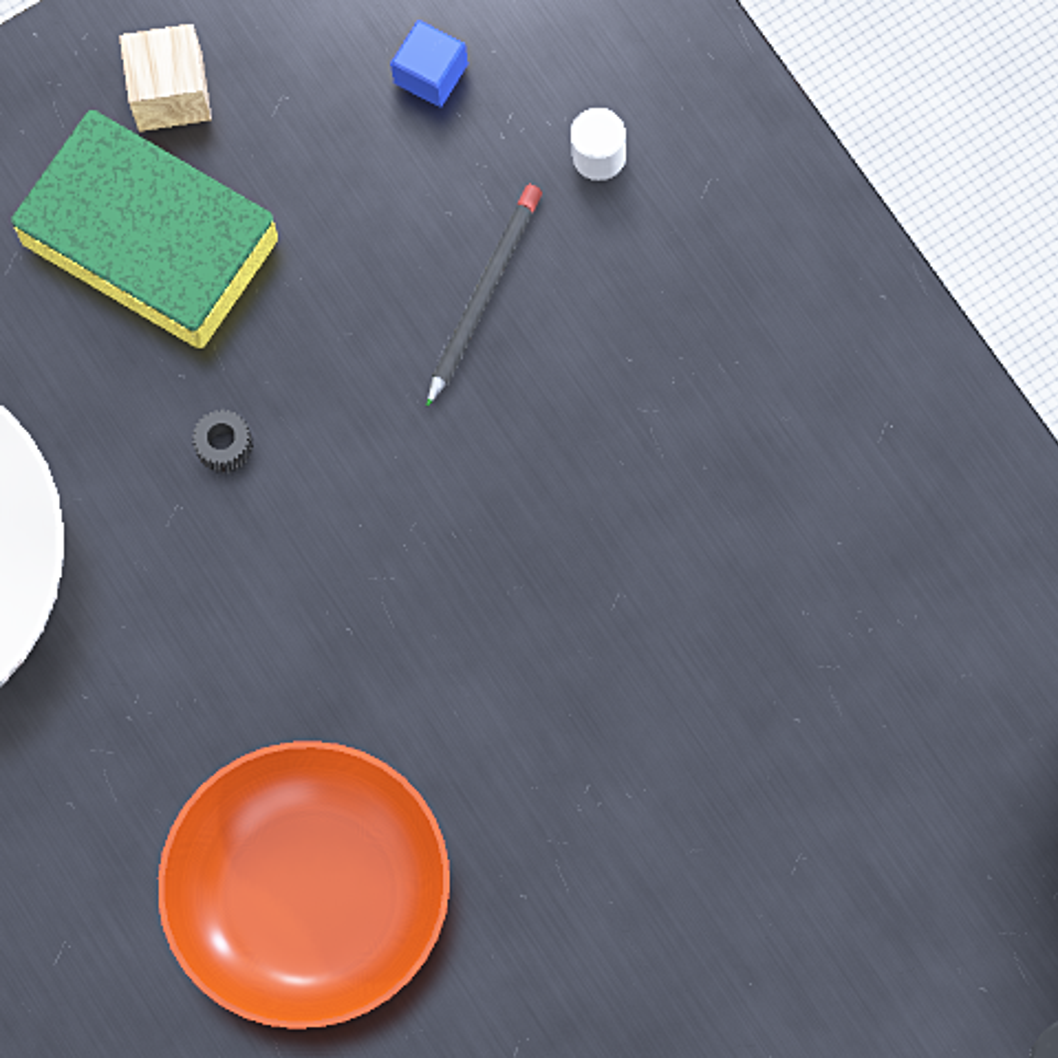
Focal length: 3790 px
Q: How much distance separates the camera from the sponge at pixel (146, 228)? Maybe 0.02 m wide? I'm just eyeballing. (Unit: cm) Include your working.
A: Actual size ≈ 7.7 cm
Edge pixels: (106, 294), (183, 163)
Size in the image = √((183 − 106)² + (294 − 163)²) = 152 px
Depth = focal length × actual size / size in the image = 3790 × 7.7 / 152 = 192.0 cm
